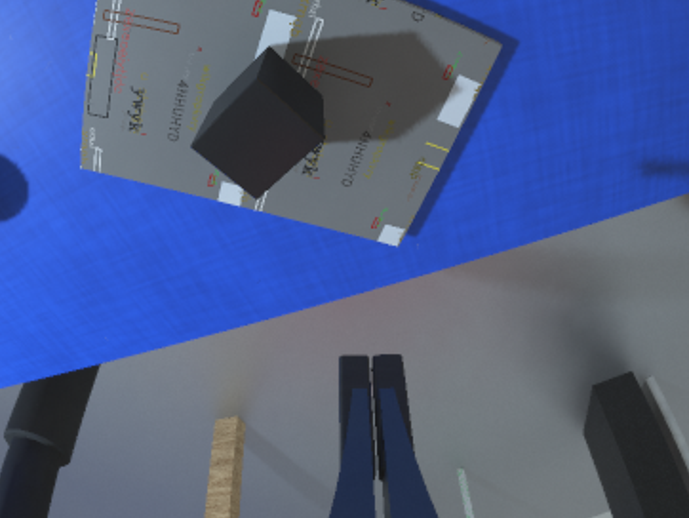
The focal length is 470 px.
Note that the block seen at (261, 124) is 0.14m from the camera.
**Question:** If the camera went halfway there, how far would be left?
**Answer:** 0.07m

